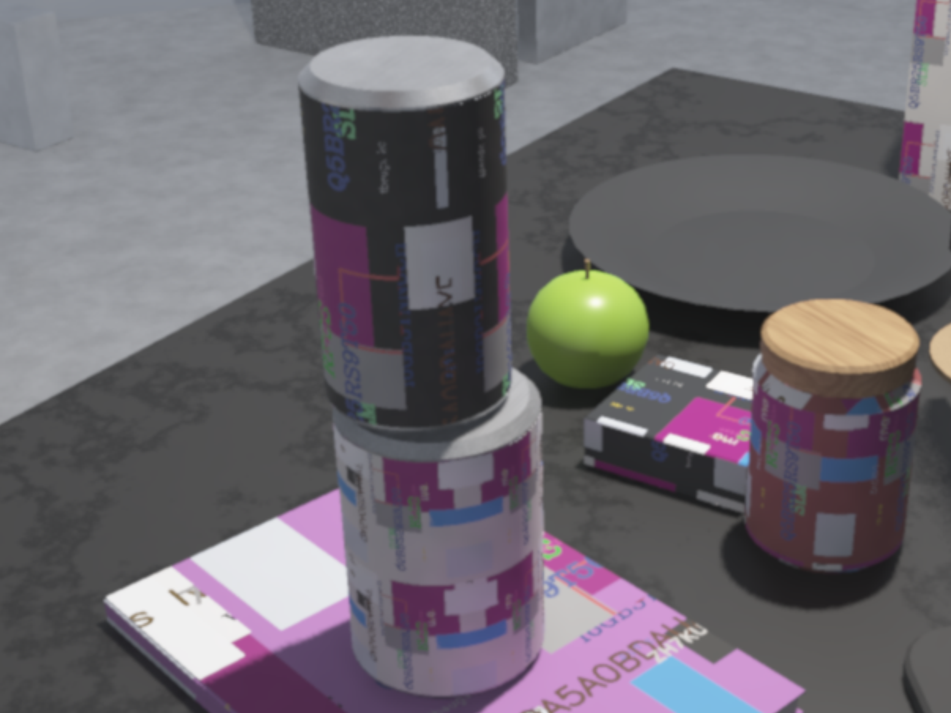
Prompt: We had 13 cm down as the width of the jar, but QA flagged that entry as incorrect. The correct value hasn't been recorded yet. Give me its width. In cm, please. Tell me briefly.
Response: Approximately 6.7 centimeters.

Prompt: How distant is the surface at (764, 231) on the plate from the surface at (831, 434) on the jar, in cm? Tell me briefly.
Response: Roughly 36.6 centimeters.

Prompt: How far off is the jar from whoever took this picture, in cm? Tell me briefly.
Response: Maybe 62.9 centimeters.

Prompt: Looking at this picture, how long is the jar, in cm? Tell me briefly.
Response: It comes to about 11.4 centimeters.

